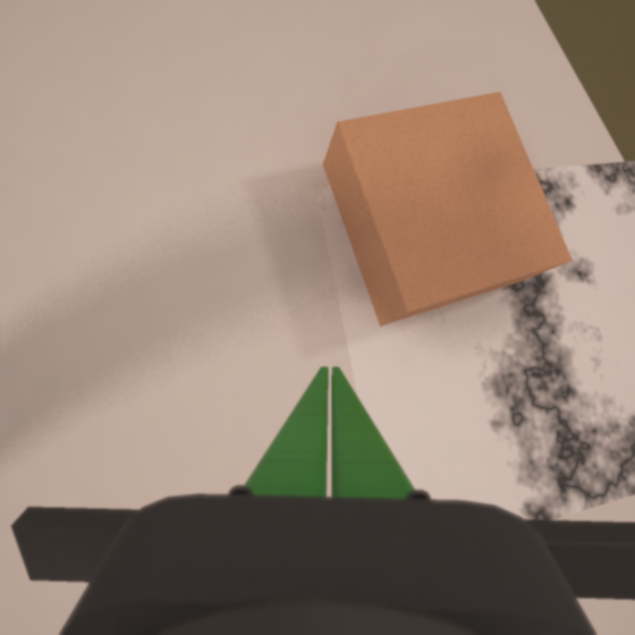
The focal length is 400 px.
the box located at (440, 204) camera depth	28.8 centimeters
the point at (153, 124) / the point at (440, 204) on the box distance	23.4 centimeters
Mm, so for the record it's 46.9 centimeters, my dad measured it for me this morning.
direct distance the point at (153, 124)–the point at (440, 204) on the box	46.9 centimeters
